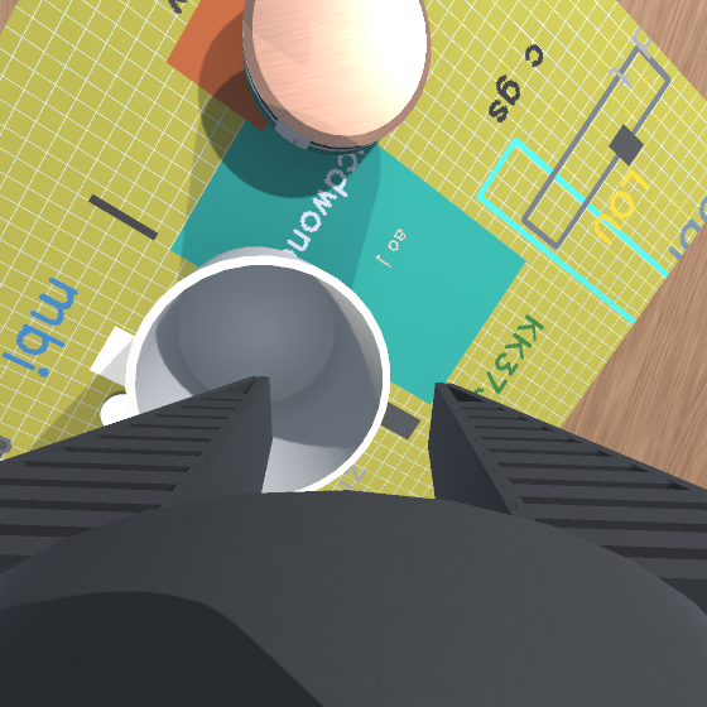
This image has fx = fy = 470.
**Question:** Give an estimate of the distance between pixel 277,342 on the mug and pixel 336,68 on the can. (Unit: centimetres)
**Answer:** 13.6

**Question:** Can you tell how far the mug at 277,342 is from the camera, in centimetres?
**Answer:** 26.2

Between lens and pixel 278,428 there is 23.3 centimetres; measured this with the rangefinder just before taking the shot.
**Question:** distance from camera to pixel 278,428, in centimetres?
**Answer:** 23.3

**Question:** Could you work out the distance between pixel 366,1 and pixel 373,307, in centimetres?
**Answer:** 14.3

